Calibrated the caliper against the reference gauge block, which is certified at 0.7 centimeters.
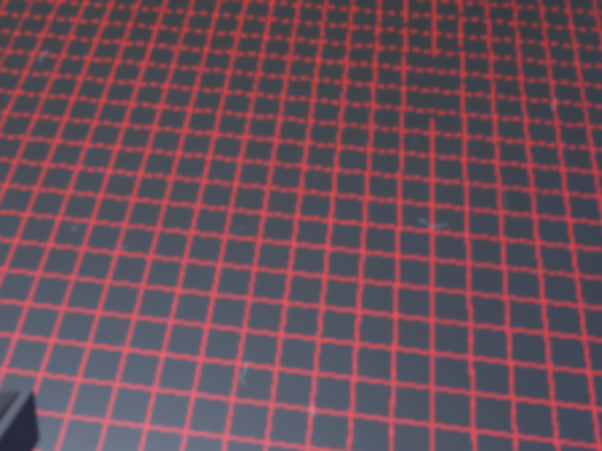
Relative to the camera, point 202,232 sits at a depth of 46.8 centimeters.
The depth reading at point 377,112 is 54.1 centimeters.
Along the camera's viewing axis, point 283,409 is 39.8 centimeters out.
